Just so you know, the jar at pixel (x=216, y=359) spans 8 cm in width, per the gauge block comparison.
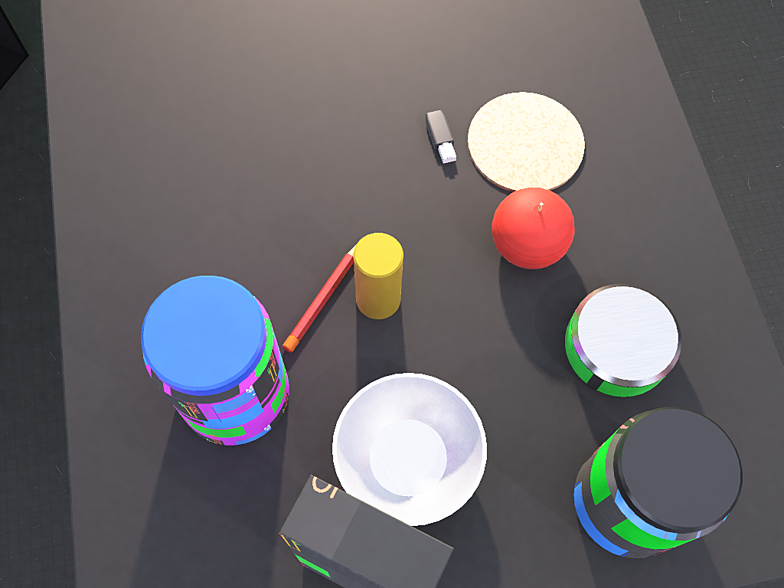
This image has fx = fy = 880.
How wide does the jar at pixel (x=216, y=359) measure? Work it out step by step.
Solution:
Physical size ≈ 8.0 cm (as stated)
Answer: 8.0 cm
